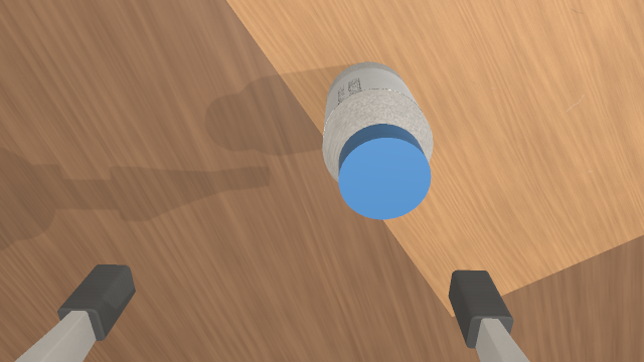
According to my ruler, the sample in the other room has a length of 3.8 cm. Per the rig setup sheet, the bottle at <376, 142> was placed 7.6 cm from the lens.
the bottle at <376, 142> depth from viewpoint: 7.6 cm.
